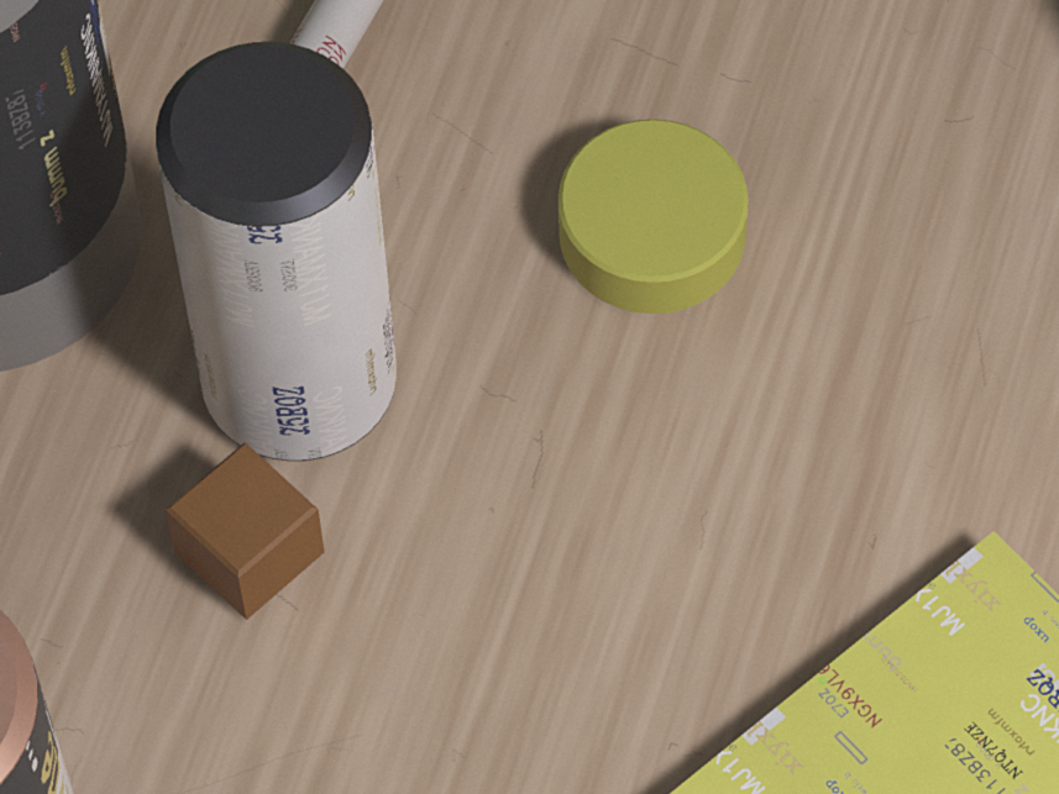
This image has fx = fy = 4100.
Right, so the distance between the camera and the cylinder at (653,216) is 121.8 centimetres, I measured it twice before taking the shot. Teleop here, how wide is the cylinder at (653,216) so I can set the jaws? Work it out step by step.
Distance: about 121.8 cm (given)
Edge pixels: (559, 216), (746, 216)
Size in pixels = 746 - 559 = 187 px
True size = distance * size in pixels / focal length = 121.8 * 187 / 4100 = 5.6 cm
